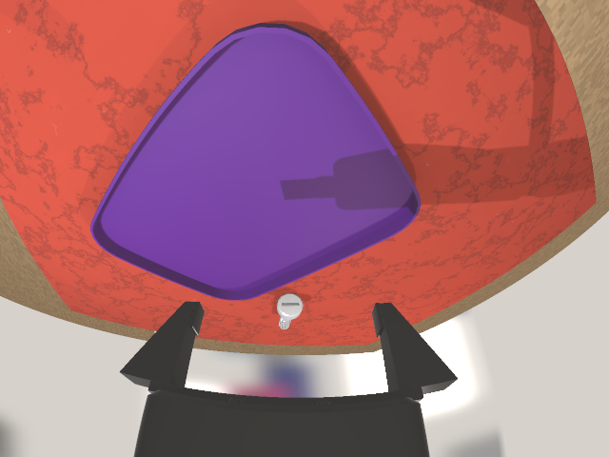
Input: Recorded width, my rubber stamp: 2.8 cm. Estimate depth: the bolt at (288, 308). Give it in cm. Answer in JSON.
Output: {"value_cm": 37.3}
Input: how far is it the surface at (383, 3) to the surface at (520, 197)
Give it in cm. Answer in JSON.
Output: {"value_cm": 29.2}
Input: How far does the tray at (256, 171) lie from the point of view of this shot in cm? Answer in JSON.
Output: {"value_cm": 19.8}
